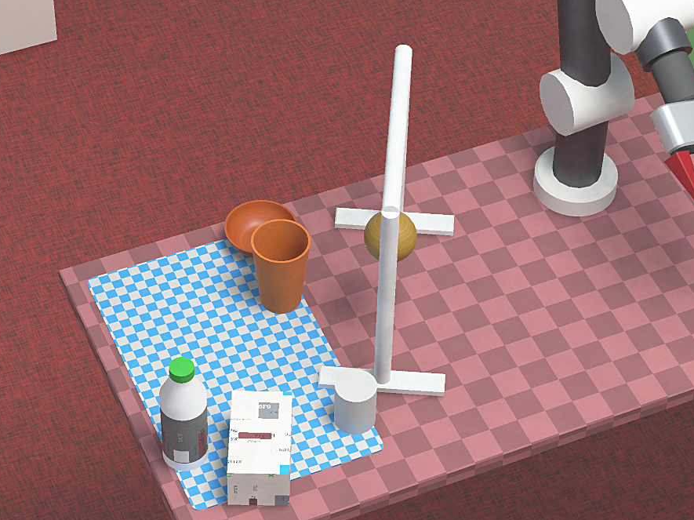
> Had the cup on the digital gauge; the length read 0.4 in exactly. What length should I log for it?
That 0.4 in doesn't fit this picture. I'd estimate 0.4 feet.
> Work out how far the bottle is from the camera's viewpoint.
roughly 9.2 feet
